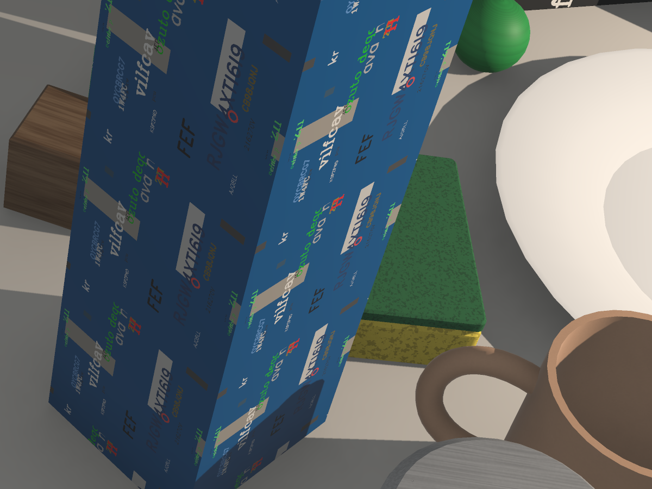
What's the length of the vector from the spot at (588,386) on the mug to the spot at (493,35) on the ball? About 230 mm
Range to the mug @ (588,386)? About 512 mm
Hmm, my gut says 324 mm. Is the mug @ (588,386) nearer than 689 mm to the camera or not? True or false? True
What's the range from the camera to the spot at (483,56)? About 688 mm
